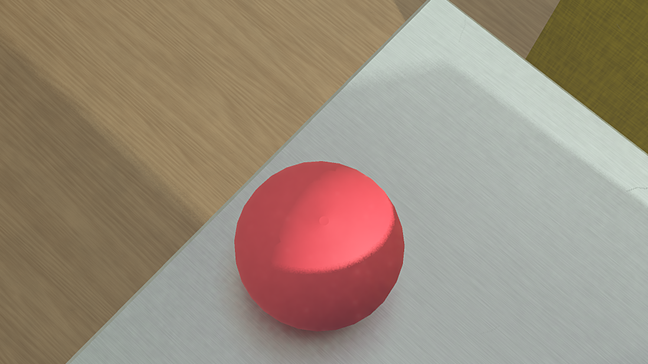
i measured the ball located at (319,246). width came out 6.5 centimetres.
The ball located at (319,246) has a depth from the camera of 32.2 centimetres.
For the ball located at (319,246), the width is 6.5 centimetres.
